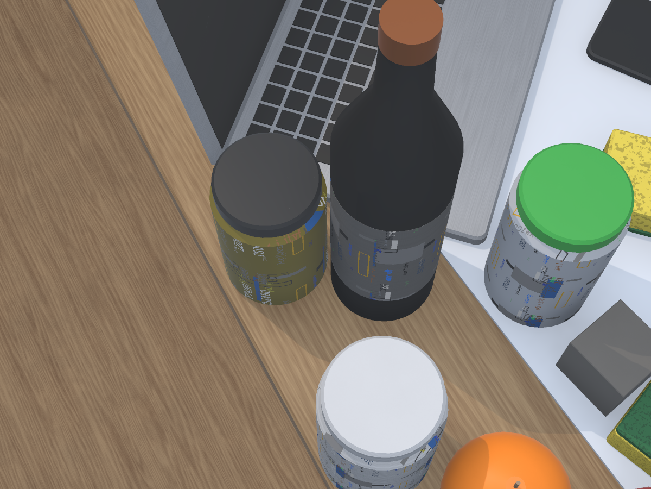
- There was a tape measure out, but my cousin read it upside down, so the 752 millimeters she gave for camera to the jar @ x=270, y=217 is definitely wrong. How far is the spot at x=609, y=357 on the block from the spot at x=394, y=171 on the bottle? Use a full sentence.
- From the spot at x=609, y=357 on the block to the spot at x=394, y=171 on the bottle it is 221 millimeters.
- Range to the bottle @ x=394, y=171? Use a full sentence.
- Relative to the camera, the bottle @ x=394, y=171 sits at a depth of 544 millimeters.
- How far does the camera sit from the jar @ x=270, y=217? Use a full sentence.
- Seen from the camera, the jar @ x=270, y=217 lies at a depth of 621 millimeters.
